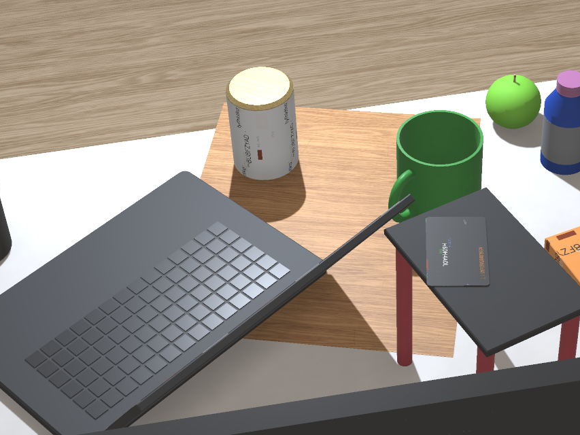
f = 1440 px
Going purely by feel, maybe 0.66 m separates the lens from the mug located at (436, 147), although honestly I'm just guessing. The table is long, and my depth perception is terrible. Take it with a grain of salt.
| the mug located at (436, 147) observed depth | 1.57 m |
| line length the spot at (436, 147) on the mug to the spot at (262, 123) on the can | 0.19 m |
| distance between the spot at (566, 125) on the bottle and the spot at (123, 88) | 1.63 m |
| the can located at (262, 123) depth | 1.55 m |
